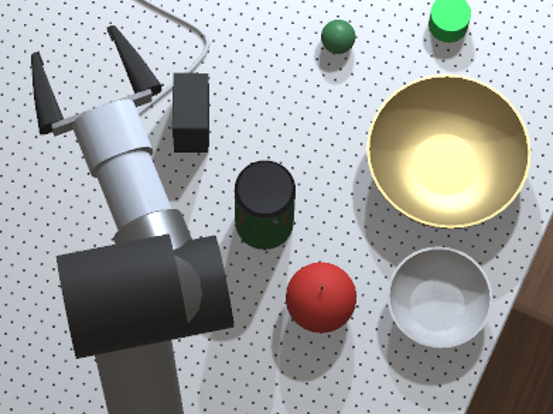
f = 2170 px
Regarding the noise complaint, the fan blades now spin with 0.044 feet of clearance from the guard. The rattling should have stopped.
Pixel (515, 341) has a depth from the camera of 10.4 feet.
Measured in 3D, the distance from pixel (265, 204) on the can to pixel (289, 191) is 0.1 feet.
